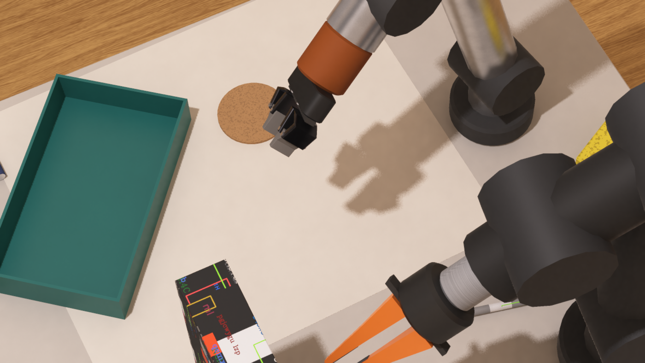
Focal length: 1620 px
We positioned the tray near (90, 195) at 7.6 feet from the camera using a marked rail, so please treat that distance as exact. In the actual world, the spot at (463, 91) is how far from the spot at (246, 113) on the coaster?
1 foot
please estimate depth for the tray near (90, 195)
7.6 feet
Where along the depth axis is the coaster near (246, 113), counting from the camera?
7.8 feet
